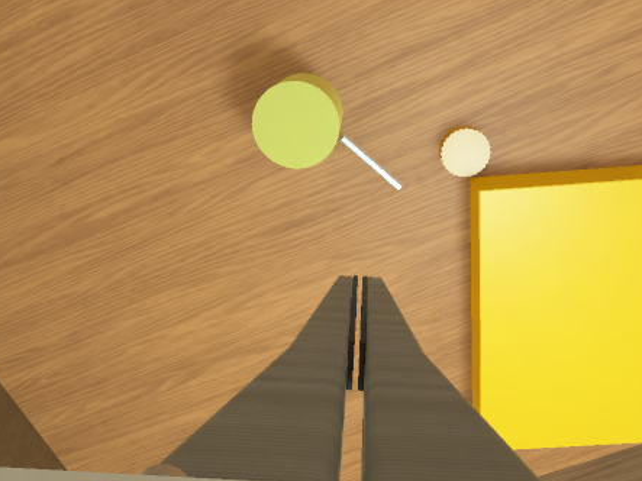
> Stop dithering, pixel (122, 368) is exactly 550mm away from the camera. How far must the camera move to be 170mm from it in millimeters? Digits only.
380
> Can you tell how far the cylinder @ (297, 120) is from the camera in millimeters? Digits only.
380
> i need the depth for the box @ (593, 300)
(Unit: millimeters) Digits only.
445
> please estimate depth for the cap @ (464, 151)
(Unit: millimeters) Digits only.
434
